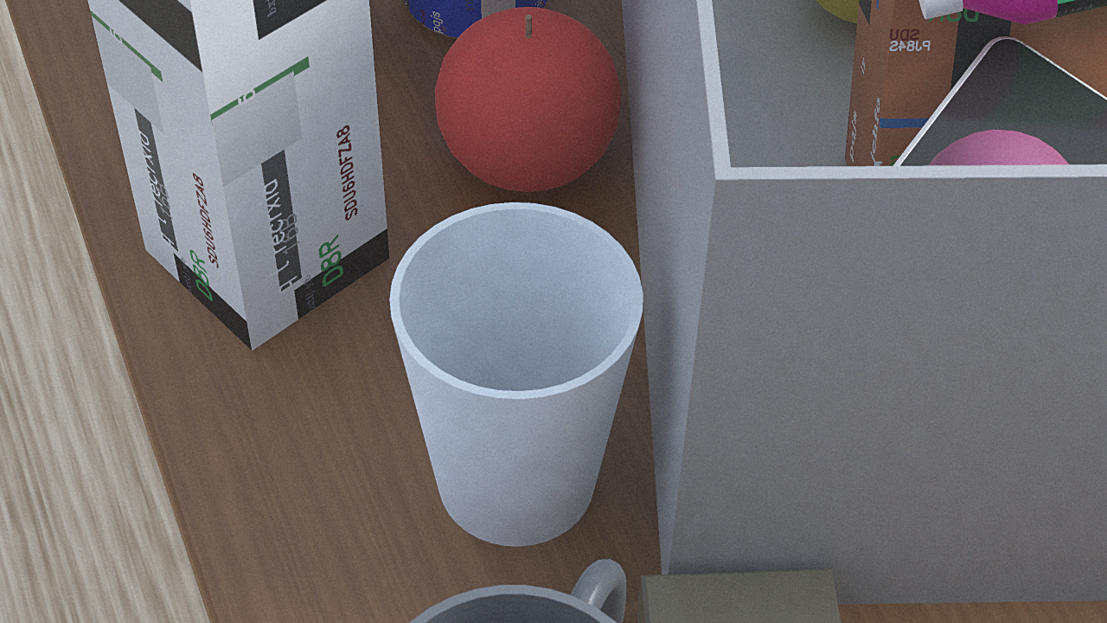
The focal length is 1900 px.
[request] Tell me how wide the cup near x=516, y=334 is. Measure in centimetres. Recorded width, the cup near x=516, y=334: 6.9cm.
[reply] 6.9
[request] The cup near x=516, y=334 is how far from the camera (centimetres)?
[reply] 61.6
